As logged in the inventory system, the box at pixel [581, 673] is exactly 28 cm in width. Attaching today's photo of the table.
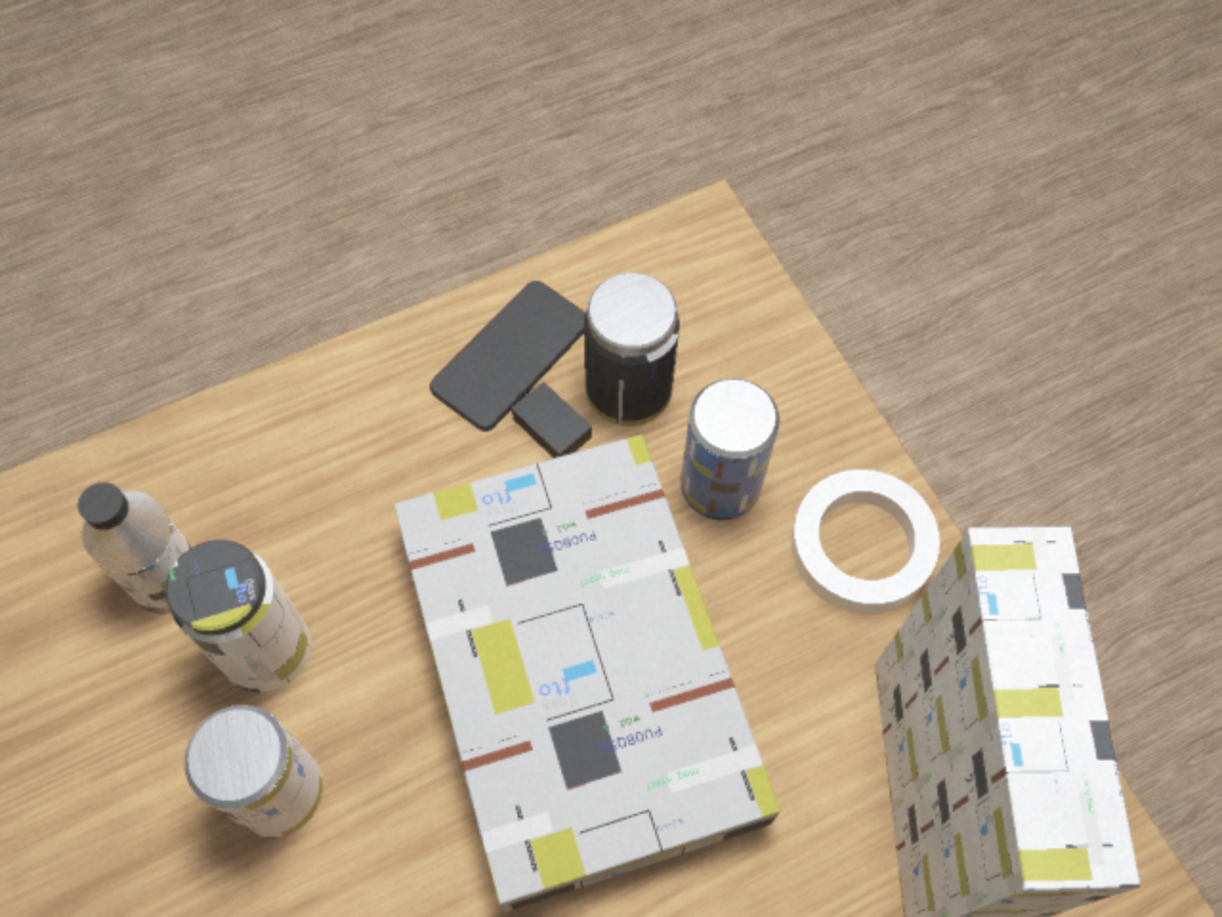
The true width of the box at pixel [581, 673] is 28 cm.
